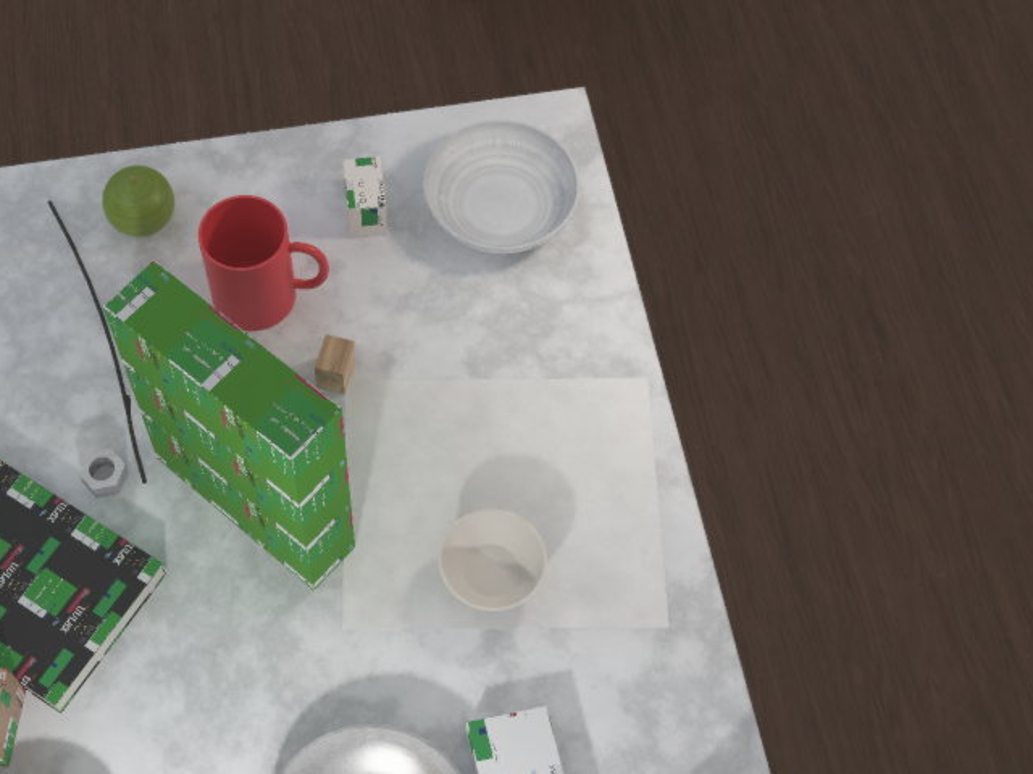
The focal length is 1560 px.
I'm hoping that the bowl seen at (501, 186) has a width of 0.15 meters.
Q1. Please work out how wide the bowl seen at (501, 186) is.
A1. around 0.16 meters

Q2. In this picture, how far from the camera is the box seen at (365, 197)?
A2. around 1.56 meters

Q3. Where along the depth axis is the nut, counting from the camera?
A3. around 1.45 meters

